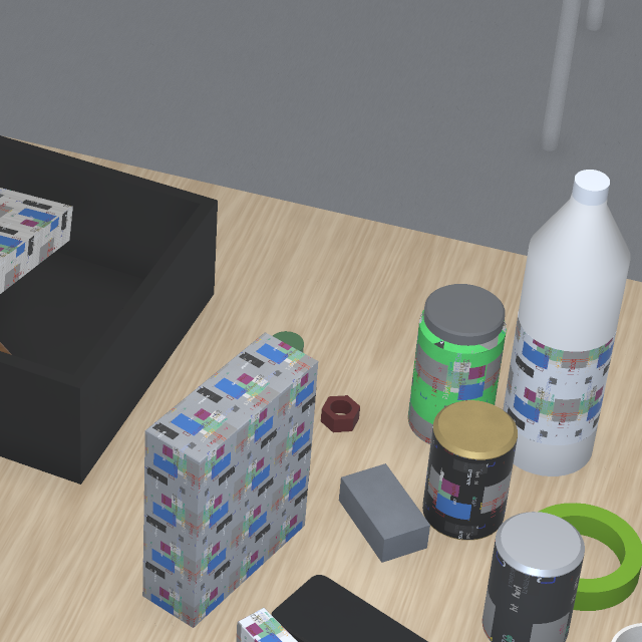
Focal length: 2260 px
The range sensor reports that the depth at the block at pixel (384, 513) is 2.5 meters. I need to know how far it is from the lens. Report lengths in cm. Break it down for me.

Distance from the camera ≈ 250.0 cm (as stated)
There's nothing to calculate: the depth is 250.0 cm.
